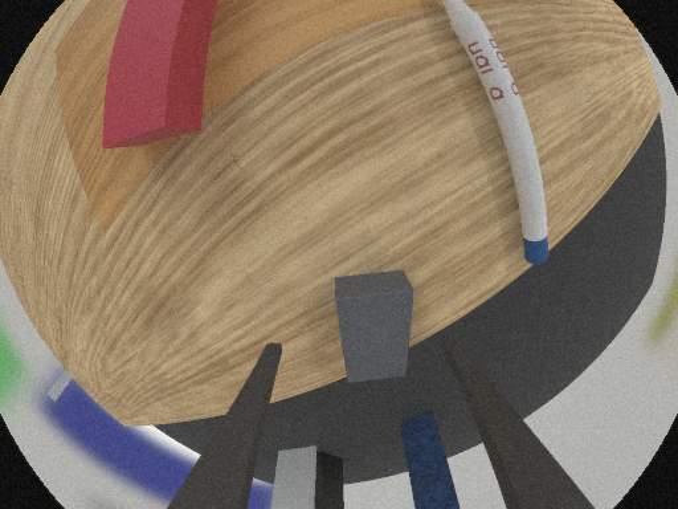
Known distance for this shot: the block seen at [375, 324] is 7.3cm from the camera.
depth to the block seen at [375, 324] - 7.3cm
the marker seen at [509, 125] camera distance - 5.2cm
